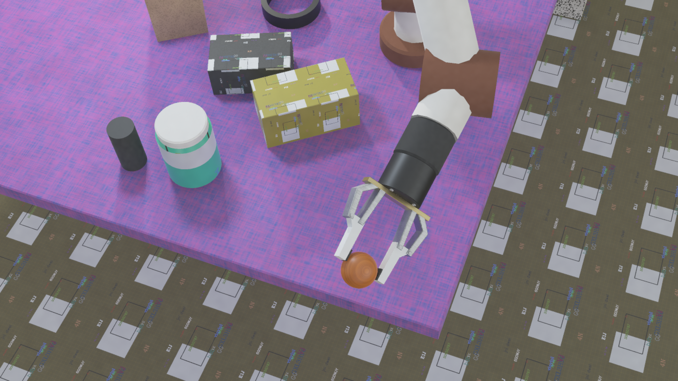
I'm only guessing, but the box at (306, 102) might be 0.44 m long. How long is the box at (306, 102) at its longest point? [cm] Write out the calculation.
Depth ≈ 122.0 cm
Edges: (257, 114), (356, 89)
Span in pixels = √((356 − 257)² + (114 − 89)²) = 102 px
Focal length ≈ 880 px
Physical span = depth × span in pixels ÷ focal length = 122.0 × 102 ÷ 880 = 14.1 cm
